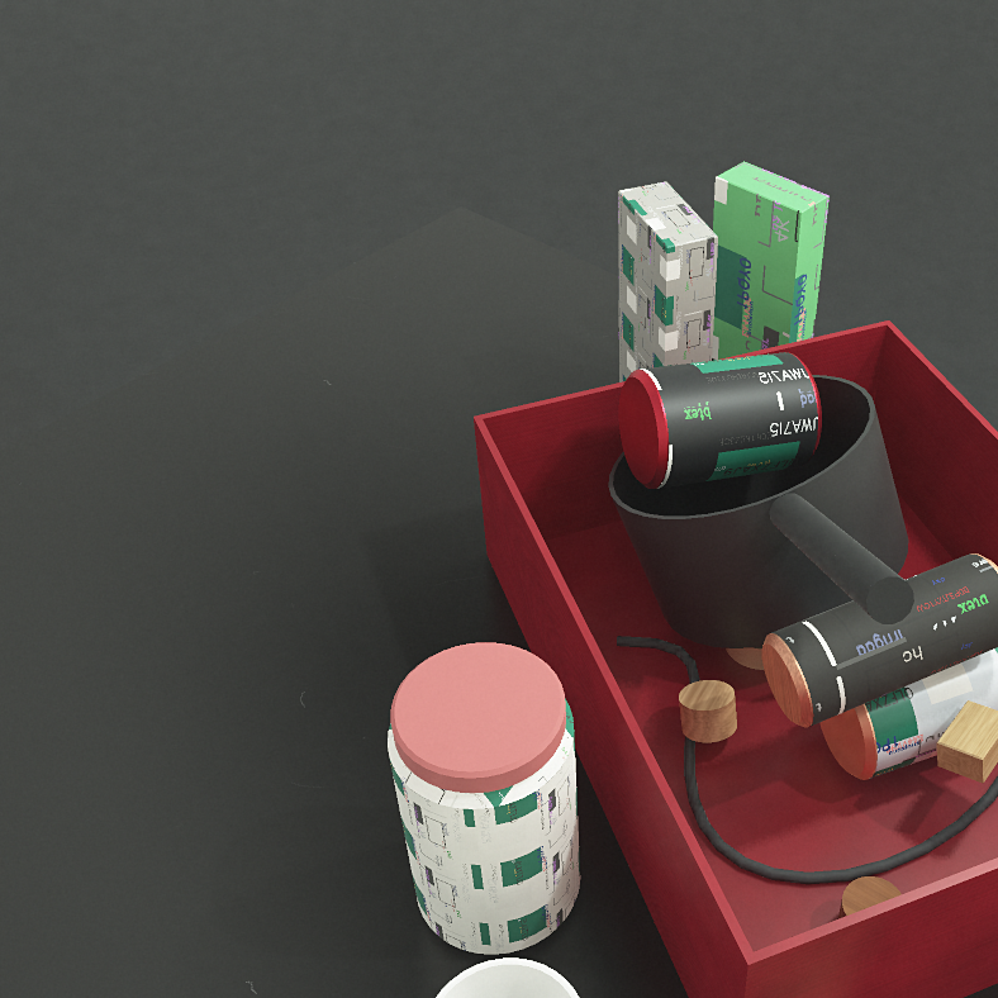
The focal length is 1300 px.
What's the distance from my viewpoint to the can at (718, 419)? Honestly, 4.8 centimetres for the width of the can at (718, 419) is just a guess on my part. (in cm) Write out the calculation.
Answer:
Physical size ≈ 7.0 cm
Edges: (713, 361), (727, 476)
Size in the image = sqrt((727 - 713)^2 + (476 - 361)^2) = 116 px
Depth = focal length * physical size / size in the image = 1300 * 7.0 / 116 = 78.4 cm
